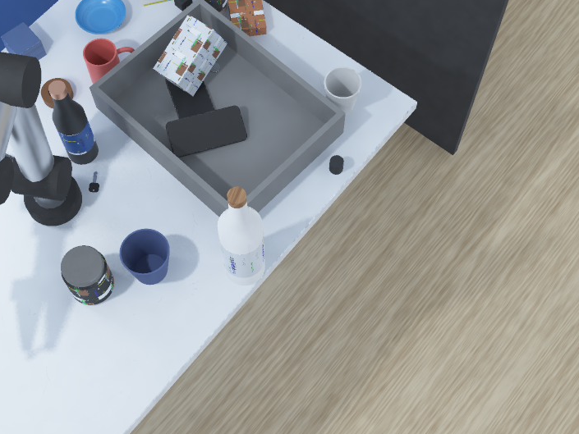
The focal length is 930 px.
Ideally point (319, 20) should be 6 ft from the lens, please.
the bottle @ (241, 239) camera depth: 5 ft
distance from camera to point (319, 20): 8.1 ft
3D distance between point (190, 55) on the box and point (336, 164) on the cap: 1.1 ft
